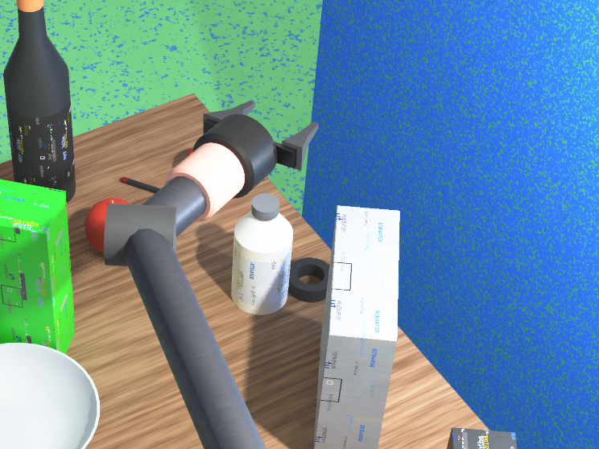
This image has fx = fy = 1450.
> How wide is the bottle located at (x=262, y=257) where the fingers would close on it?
6 cm
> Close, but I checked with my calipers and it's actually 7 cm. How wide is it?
7 cm
